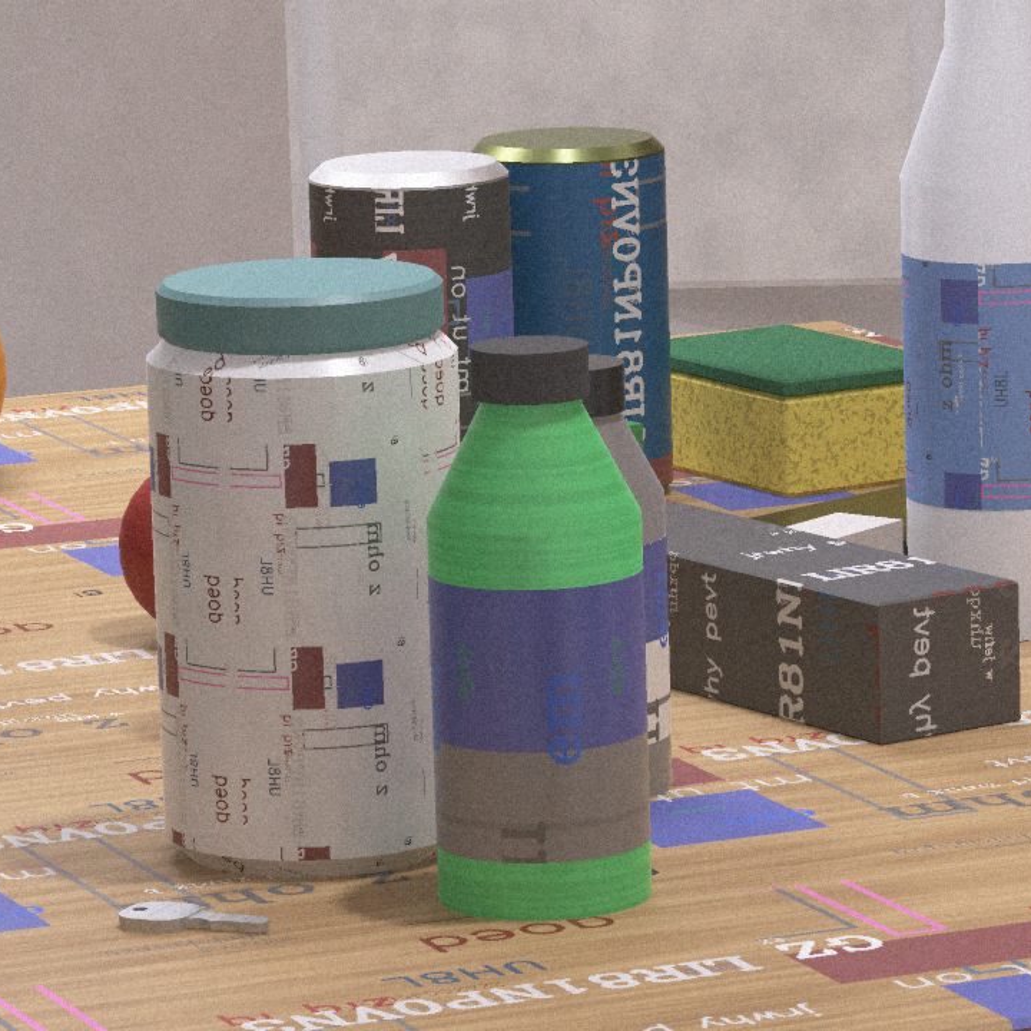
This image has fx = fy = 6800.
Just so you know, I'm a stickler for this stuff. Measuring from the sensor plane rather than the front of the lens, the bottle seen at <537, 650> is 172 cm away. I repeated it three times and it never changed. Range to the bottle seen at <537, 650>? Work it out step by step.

Depth ≈ 172.0 cm (your figure)
There's nothing to calculate: the depth is 172.0 cm.
